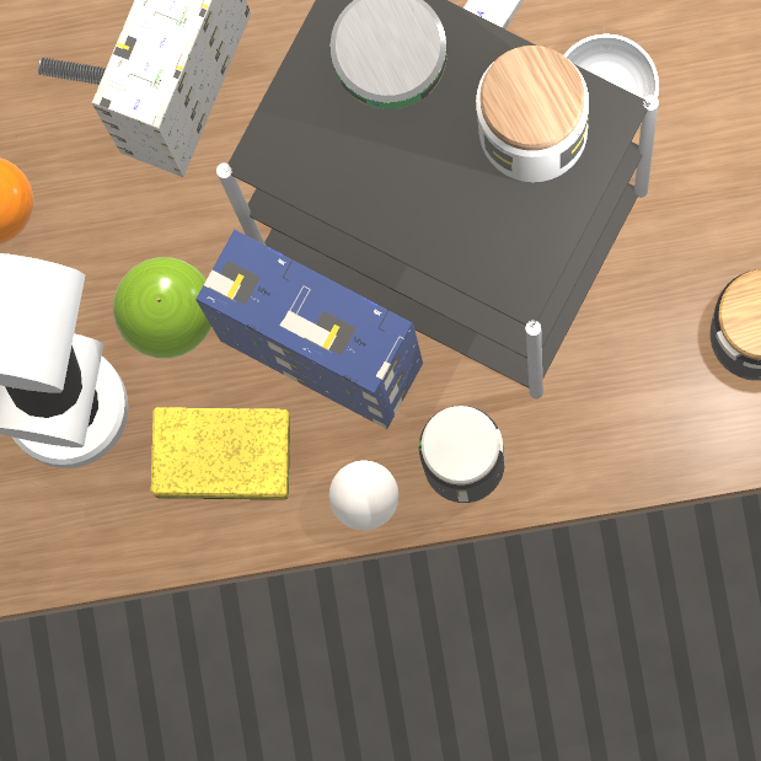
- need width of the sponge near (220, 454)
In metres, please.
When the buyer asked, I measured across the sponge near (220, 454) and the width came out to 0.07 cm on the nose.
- 0.07 cm can't be right. It looks like about 0.07 m.
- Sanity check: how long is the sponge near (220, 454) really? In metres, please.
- 0.11 m
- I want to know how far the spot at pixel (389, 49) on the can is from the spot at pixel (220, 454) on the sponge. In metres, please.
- 0.47 m
